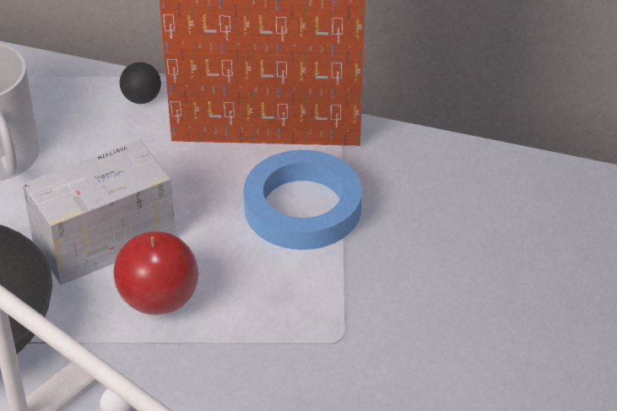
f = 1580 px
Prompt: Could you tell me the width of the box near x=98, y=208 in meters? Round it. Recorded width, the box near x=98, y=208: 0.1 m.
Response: 0.1

